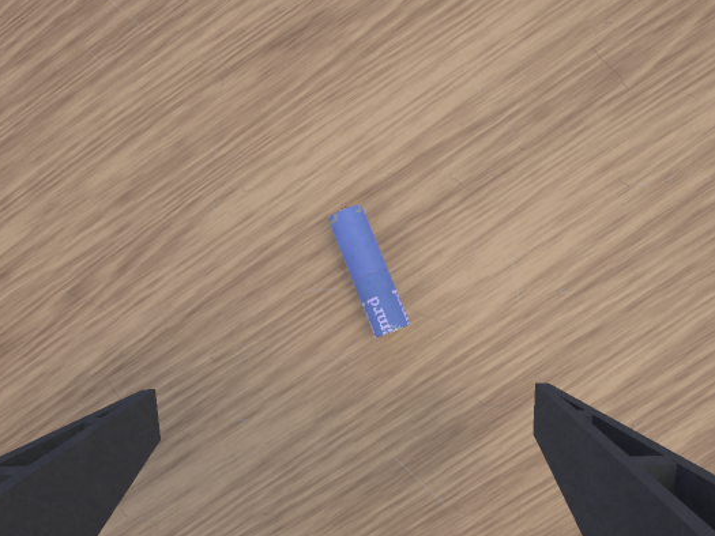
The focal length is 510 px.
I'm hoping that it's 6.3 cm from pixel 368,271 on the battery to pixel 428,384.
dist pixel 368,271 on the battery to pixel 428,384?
approx 5 cm

